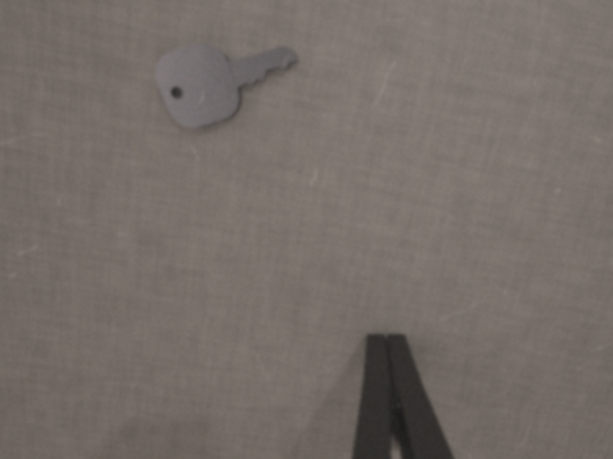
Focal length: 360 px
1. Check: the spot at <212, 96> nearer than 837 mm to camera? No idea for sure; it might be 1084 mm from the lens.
Yes.
